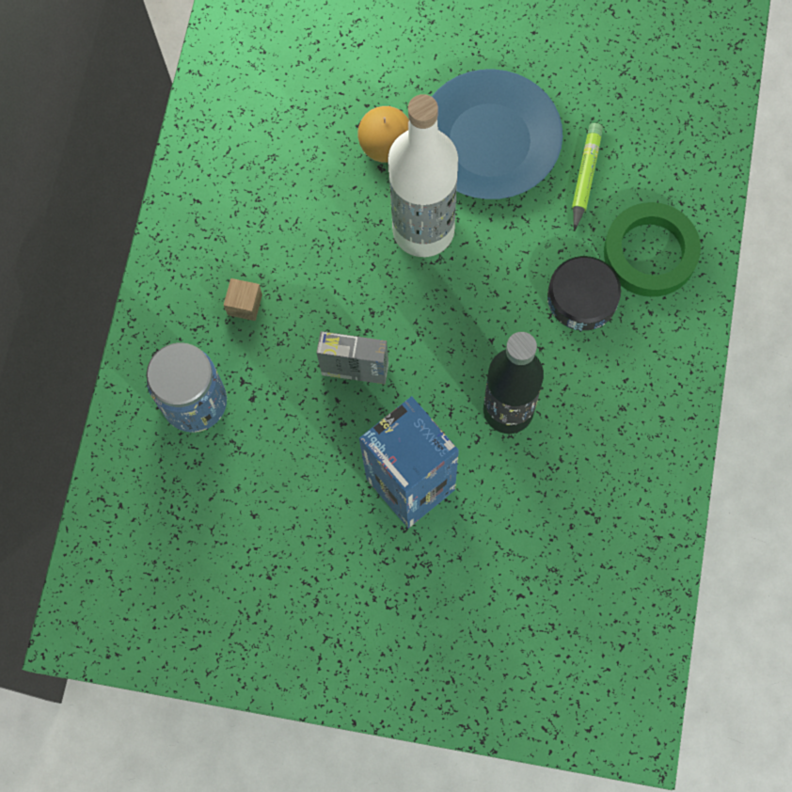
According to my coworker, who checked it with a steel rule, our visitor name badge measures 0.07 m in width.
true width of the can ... 0.08 m
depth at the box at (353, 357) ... 1.54 m
